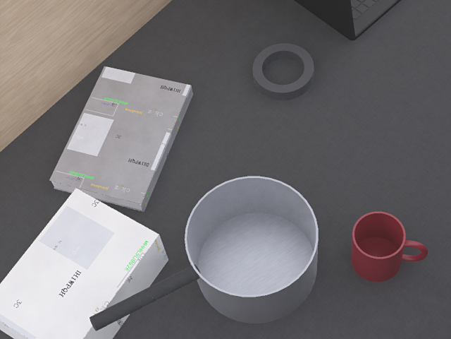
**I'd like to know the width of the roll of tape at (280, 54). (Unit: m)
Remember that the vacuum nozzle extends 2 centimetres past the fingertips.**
Measured across, the roll of tape at (280, 54) comes to 0.11 m.

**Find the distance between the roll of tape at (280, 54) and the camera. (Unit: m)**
The distance between the lens and the roll of tape at (280, 54) is 1.62 m.

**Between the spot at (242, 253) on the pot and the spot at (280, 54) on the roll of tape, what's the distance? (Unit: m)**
As the crow flies, the spot at (242, 253) on the pot to the spot at (280, 54) on the roll of tape is 0.4 m.

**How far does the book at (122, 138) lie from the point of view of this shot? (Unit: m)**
The camera sees the book at (122, 138) at a depth of 1.54 m.

